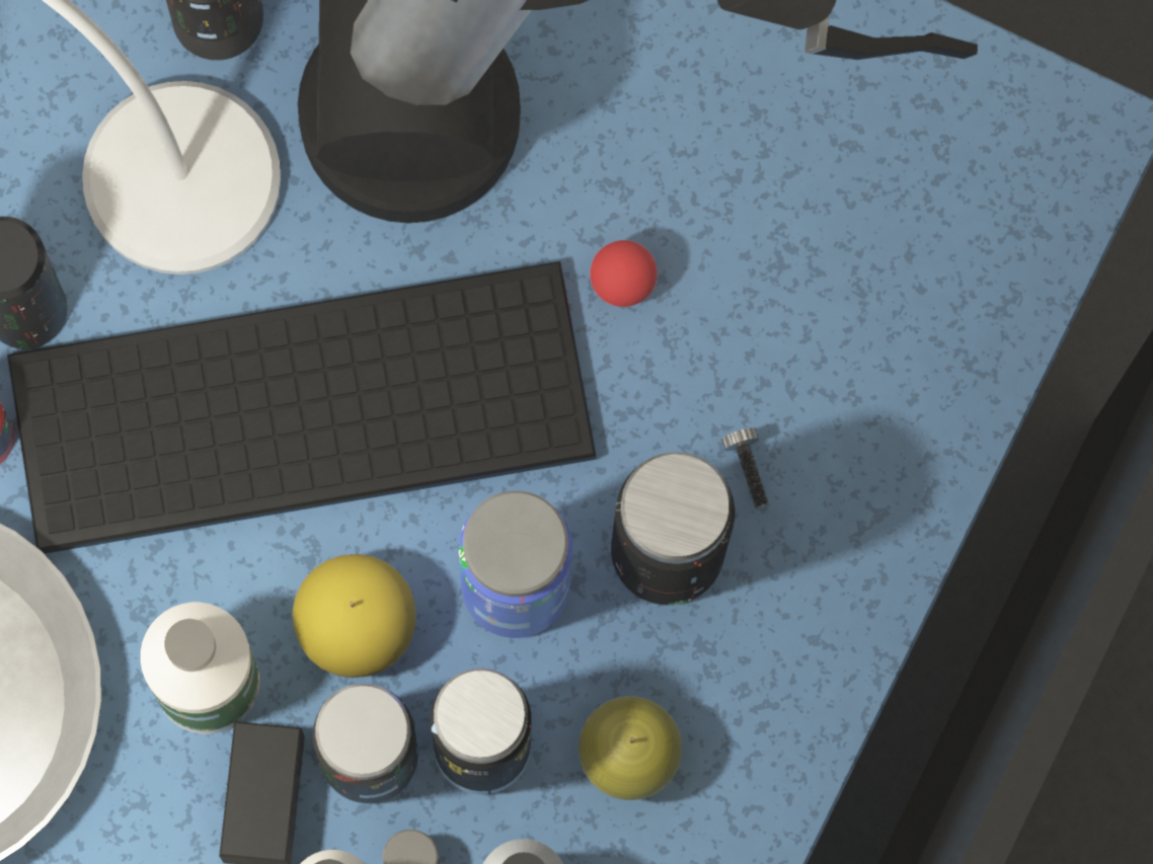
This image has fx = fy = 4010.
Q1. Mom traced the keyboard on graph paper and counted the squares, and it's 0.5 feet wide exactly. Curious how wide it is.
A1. 0.5 feet

